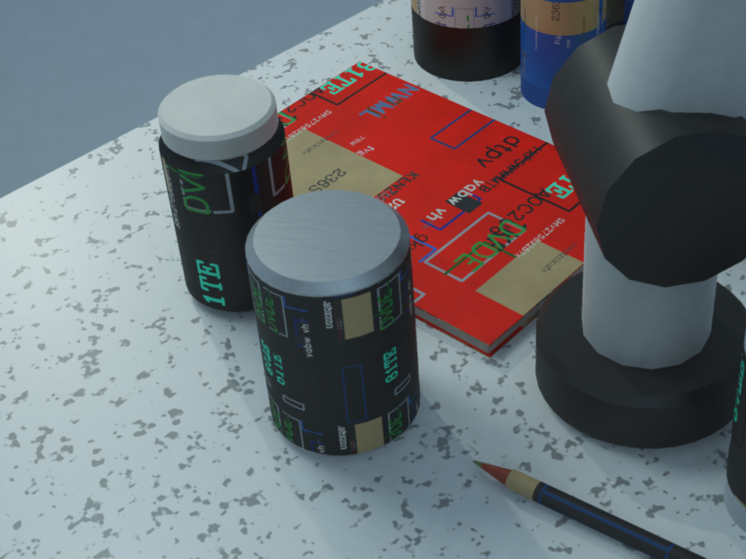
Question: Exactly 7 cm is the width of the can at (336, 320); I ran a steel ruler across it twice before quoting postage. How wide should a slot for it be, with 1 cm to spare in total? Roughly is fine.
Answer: 8 cm

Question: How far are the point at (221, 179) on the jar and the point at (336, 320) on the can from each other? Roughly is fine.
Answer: ~12 cm

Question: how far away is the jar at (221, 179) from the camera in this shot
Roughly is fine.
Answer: ~69 cm

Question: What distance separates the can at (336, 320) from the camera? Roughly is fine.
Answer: ~61 cm

